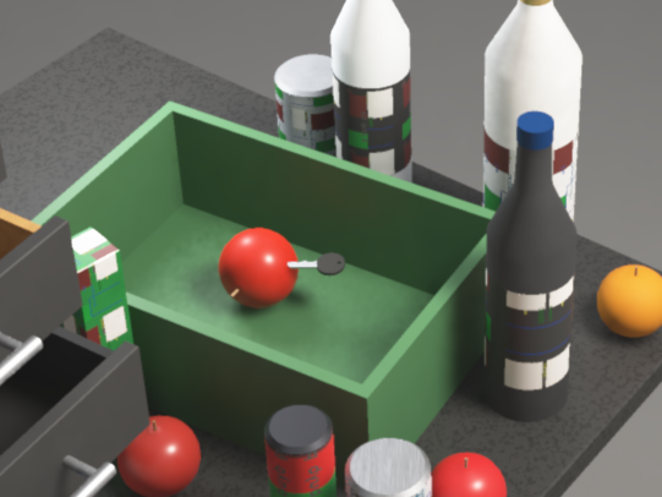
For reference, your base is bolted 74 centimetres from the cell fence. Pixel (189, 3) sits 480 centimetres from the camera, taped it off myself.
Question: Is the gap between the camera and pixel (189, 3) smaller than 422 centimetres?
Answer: No.

